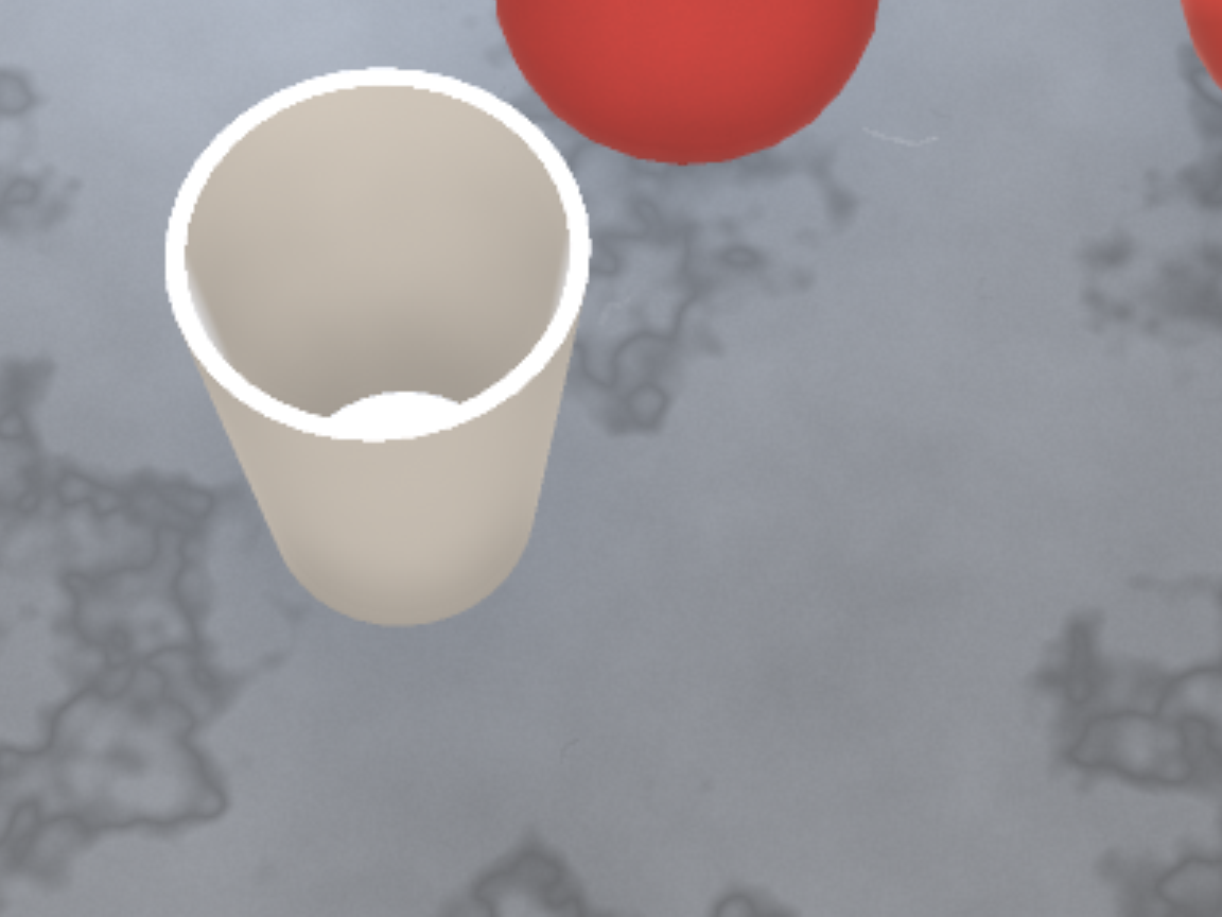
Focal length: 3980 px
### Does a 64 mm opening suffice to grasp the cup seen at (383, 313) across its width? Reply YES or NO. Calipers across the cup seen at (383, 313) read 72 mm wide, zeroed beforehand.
NO.

